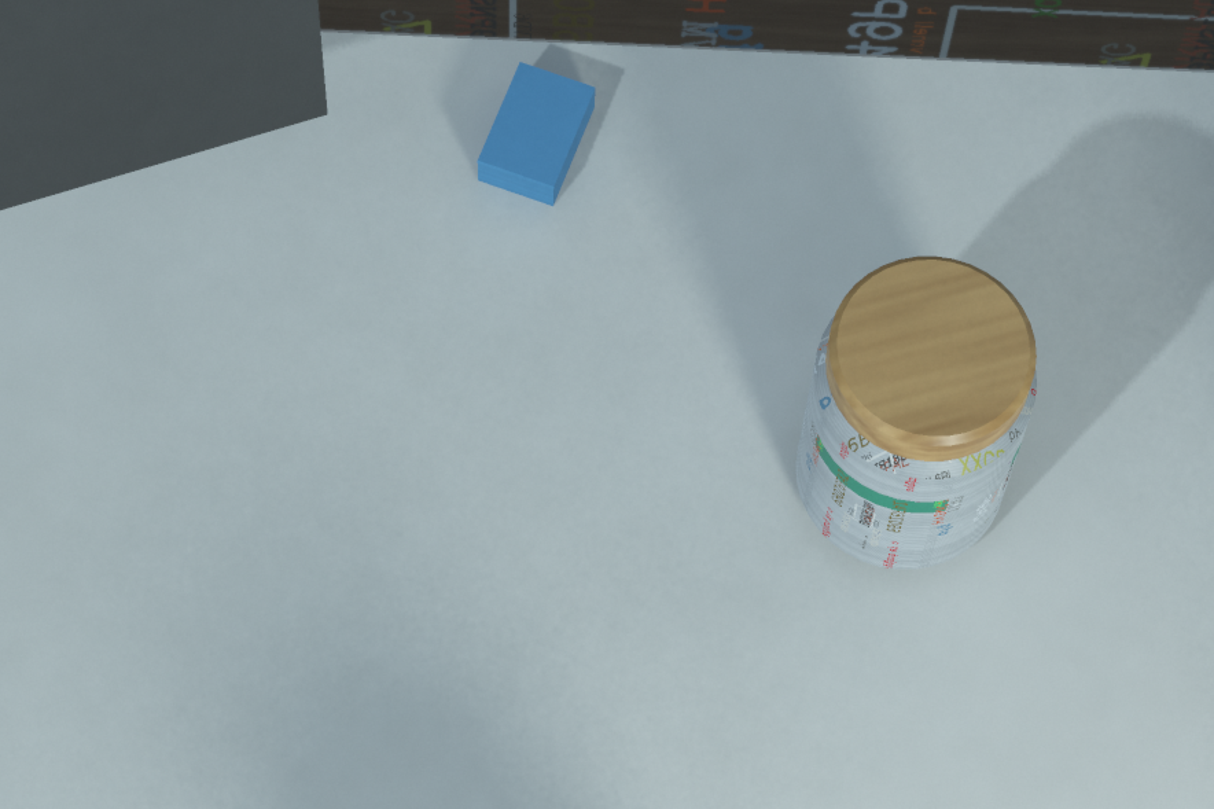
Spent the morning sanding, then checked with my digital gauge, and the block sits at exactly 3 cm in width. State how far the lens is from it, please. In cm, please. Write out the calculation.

True span ≈ 3.0 cm (your figure)
Endpoints: (495, 117), (575, 150)
Apparent span = √((575 − 495)² + (150 − 117)²) = 87 px
Focal length ≈ 3800 px
Distance from the camera = focal length × true span / apparent span = 3800 × 3.0 / 87 = 131.0 cm
